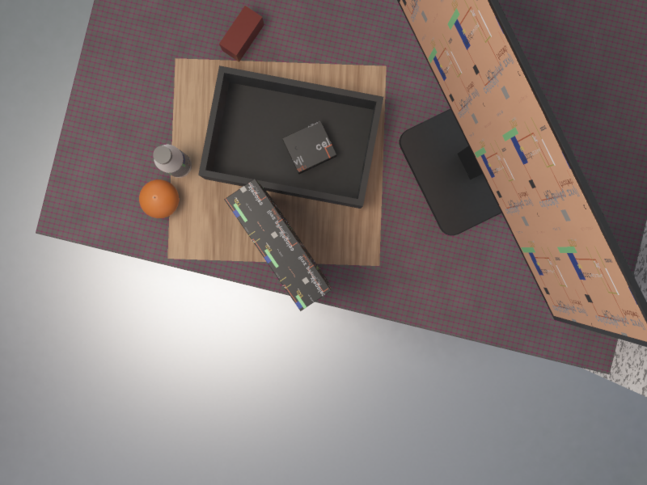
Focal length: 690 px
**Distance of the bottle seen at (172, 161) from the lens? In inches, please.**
Approximately 47 in

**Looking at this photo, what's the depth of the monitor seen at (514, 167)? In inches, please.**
Approximately 39 in

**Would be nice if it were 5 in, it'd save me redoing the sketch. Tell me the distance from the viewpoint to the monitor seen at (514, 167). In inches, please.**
Approximately 39 in

